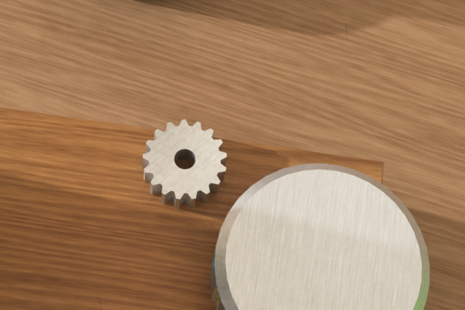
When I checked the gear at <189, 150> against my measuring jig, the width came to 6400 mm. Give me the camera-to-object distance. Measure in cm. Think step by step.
6400 mm can't be right, so I'll go by the picture.
Real size ≈ 3.5 cm
Endpoints: (142, 164), (225, 164)
Size in the image = 225 - 142 = 83 px
Focal length ≈ 1320 px
Distance from the camera = focal length × real size / size in the image = 1320 × 3.5 / 83 = 55.7 cm
